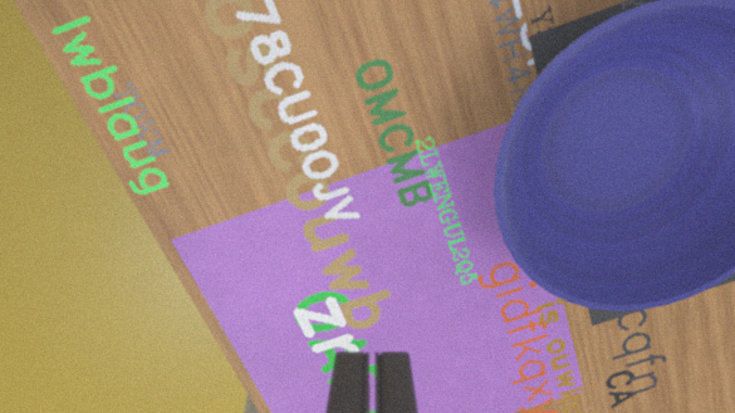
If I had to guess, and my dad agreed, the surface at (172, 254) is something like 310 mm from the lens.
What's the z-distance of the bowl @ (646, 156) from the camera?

around 243 mm

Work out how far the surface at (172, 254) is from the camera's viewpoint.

around 255 mm

